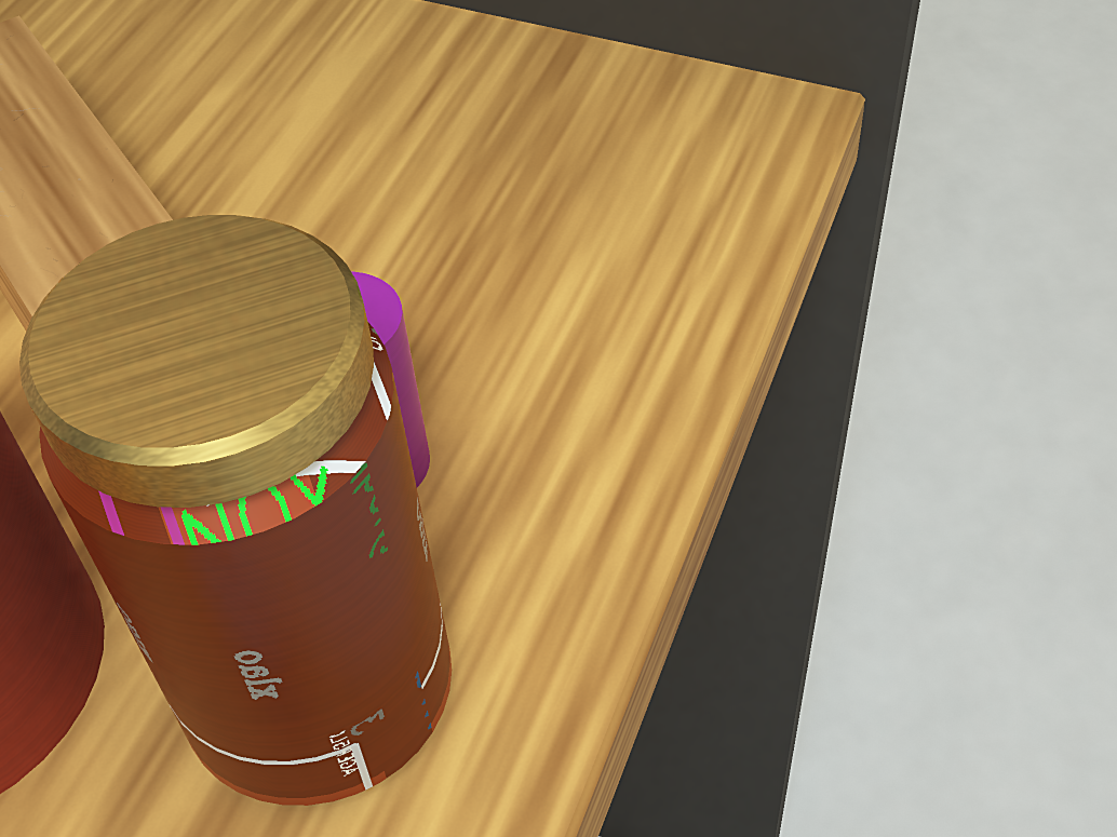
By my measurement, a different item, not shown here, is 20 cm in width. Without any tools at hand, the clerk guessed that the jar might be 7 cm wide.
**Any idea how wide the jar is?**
5.7 cm

